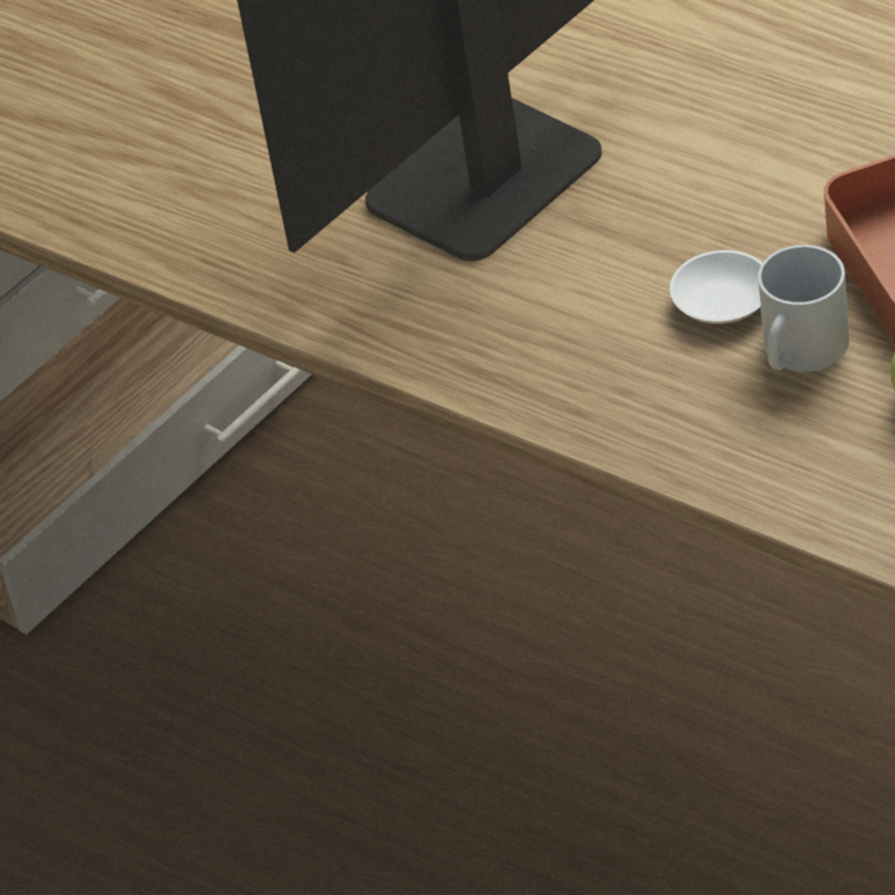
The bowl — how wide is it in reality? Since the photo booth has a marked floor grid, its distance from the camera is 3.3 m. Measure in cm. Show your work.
Depth = 330.0 cm (as stated)
Edge pixels: (670, 287), (758, 287)
Size in pixels = 758 − 670 = 88 px
Focal length ≈ 4000 px
Physical size = depth × size in pixels ÷ focal length = 330.0 × 88 ÷ 4000 = 7.3 cm
